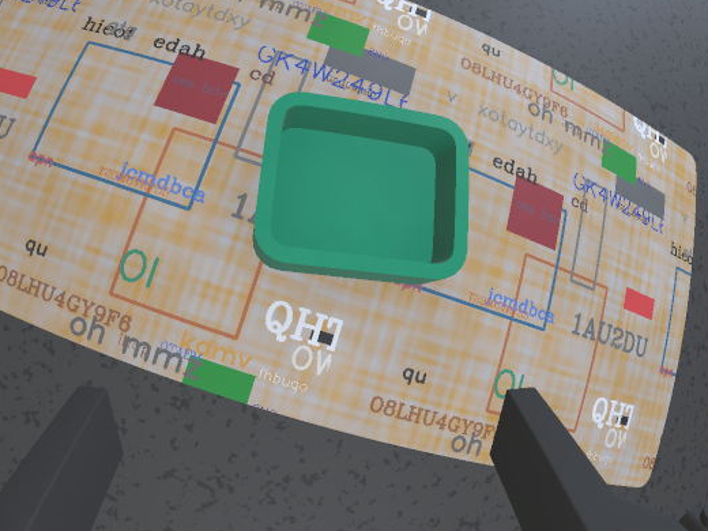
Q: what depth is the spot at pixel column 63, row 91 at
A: 20.3cm
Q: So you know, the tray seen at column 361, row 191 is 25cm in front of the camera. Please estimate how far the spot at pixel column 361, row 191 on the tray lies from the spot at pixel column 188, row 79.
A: 11.3cm
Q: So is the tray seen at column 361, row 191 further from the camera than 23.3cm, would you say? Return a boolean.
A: True
